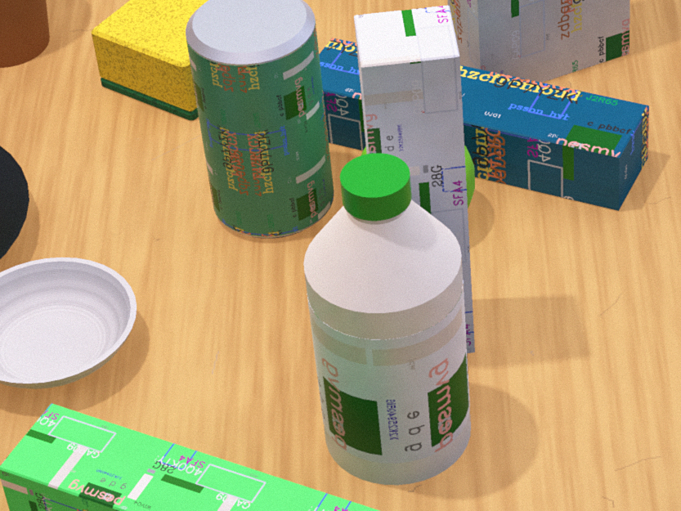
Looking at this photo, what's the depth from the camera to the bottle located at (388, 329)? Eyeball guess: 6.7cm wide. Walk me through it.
Real size: about 6.8 cm
Edge pixels: (311, 323), (464, 313)
Size in pixels = sqrt((464 - 311)^2 + (323 - 313)^2) = 153 px
Focal length: about 2000 px
Distance from the camera = focal length * real size / size in pixels = 2000 * 6.8 / 153 = 88.9 cm
